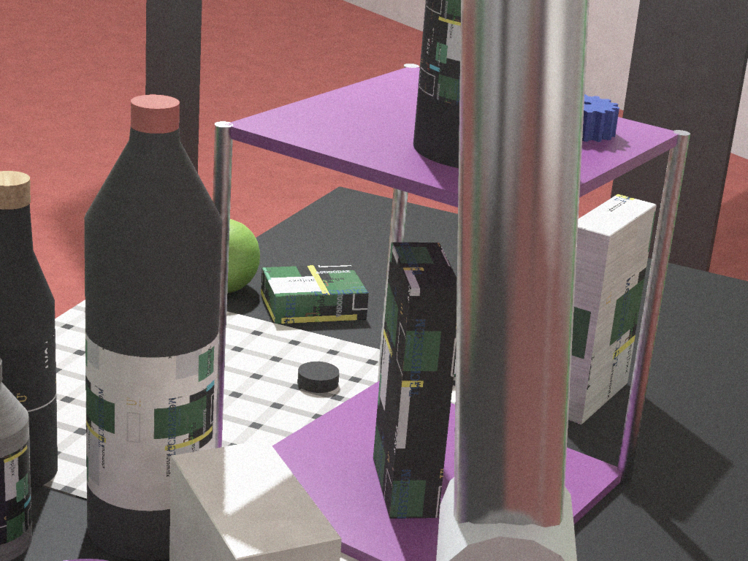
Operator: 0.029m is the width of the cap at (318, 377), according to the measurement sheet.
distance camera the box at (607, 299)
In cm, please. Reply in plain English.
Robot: The depth is 95.8cm.
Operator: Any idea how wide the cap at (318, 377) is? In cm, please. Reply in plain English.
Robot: I'll go with the given 2.9cm.
